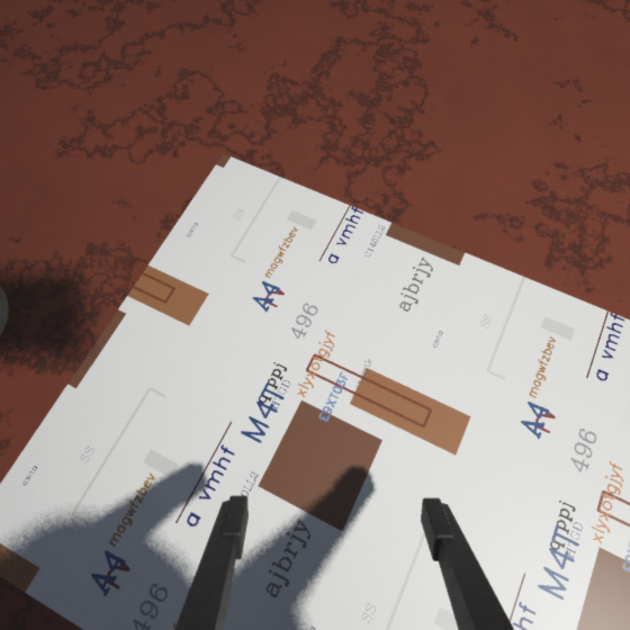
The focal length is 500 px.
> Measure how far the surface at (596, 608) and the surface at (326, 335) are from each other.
~14.6 cm
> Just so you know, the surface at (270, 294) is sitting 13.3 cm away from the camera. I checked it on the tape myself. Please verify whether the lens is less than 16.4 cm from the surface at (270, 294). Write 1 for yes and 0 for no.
1
